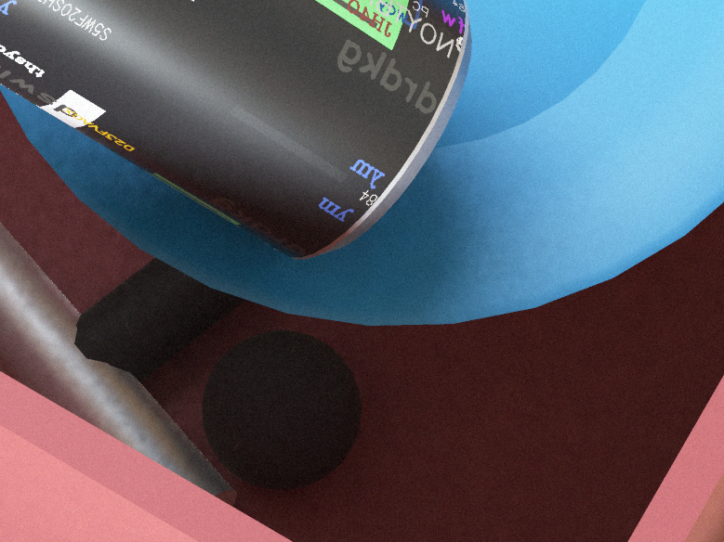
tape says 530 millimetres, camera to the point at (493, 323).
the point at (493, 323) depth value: 530 millimetres.
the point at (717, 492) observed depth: 343 millimetres.
